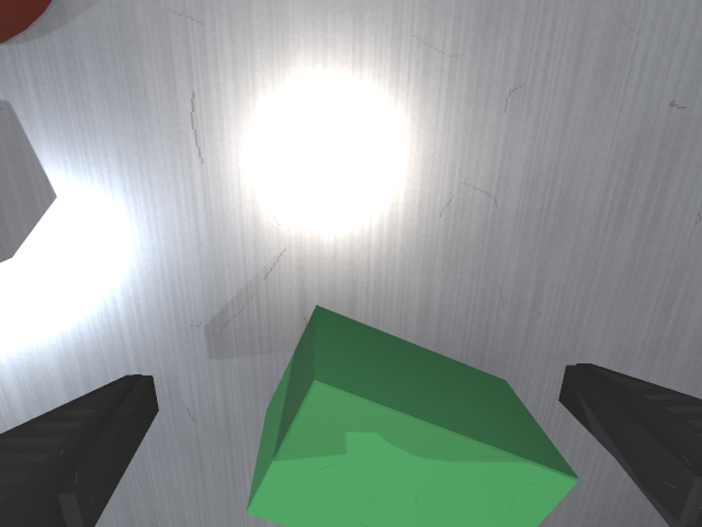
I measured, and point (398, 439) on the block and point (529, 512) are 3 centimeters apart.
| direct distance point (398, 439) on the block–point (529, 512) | 3 centimeters |
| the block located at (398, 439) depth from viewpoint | 6 centimeters |
